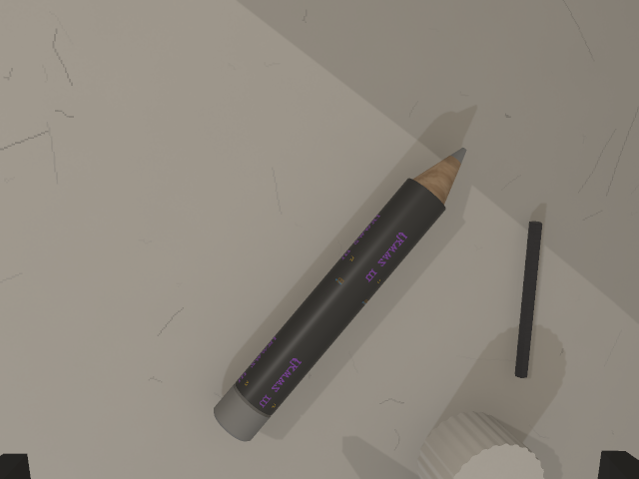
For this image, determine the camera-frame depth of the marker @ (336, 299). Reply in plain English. About 19.9cm.
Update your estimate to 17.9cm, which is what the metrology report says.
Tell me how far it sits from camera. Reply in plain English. The depth is 17.9cm.
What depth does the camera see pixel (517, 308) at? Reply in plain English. The camera is 21.5cm from pixel (517, 308).
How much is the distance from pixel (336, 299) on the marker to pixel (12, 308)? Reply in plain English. I get 9.2cm.
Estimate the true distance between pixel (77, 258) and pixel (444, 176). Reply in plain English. Straight line: 11cm.
